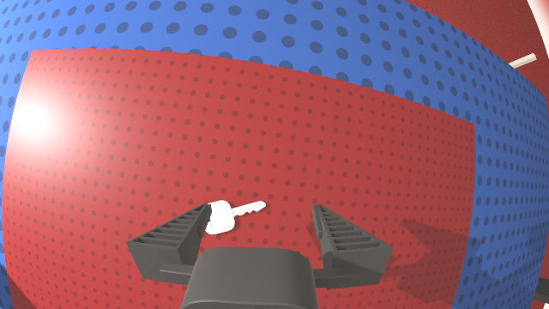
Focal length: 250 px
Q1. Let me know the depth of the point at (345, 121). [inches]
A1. 9in

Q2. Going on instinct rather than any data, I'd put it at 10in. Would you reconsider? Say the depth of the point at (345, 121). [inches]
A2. 9in

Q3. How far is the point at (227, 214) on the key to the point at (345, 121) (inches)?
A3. 6in

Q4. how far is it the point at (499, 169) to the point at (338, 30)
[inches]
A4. 13in

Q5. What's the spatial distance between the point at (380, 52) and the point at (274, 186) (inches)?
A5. 8in

